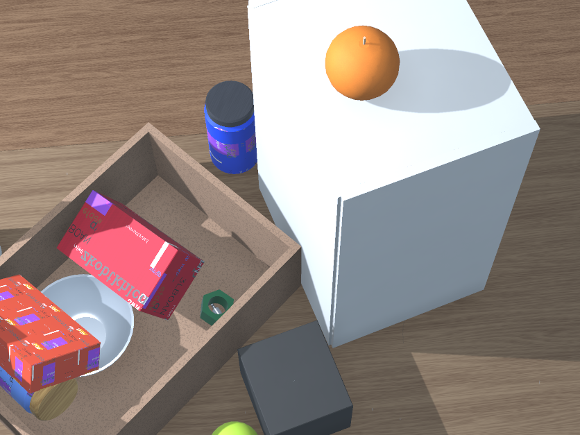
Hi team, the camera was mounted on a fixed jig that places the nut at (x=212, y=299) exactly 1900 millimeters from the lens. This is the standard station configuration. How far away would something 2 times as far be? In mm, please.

3800

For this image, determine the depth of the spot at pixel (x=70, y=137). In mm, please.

3247

